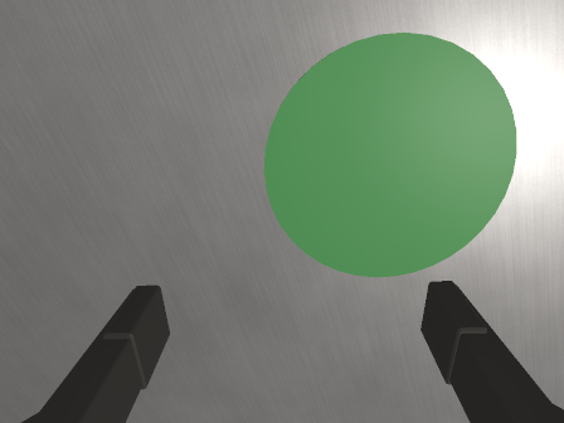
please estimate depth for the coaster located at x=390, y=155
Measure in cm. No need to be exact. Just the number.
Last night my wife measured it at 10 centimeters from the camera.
10

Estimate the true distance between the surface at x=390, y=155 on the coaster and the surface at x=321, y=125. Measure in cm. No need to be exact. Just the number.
2

